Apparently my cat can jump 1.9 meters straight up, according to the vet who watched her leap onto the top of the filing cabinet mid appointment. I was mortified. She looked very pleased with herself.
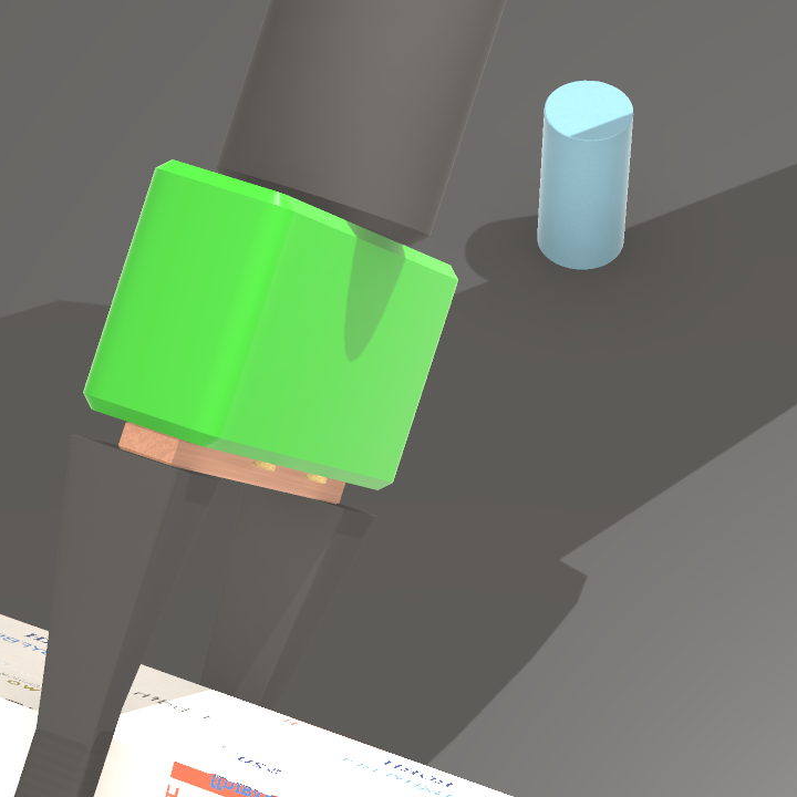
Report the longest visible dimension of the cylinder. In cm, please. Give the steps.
Depth ≈ 126.7 cm
Edges: (580, 268), (590, 81)
Apparent size = √((590 - 580)² + (268 - 81)²) = 187 px
Focal length ≈ 4310 px
Actual size = depth · apparent size / focal length = 126.7 · 187 / 4310 = 5.5 cm
